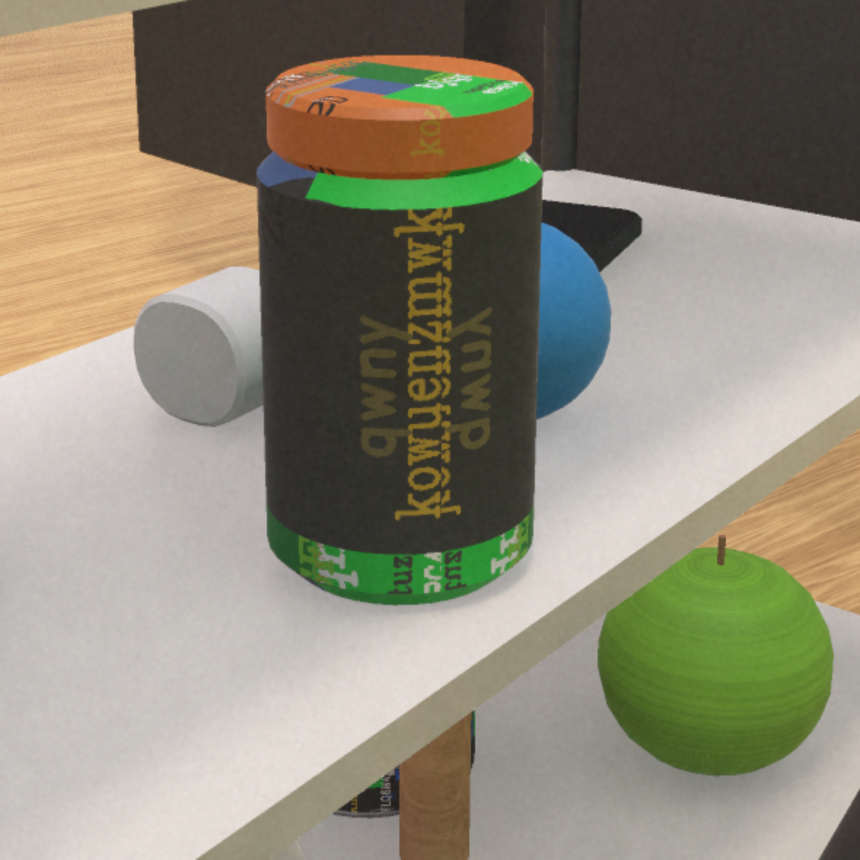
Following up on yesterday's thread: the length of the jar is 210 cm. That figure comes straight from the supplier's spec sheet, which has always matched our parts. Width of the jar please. 6.1 cm
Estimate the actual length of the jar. Roughly 12.2 cm. The 210 cm figure must have the wrong number or unit.
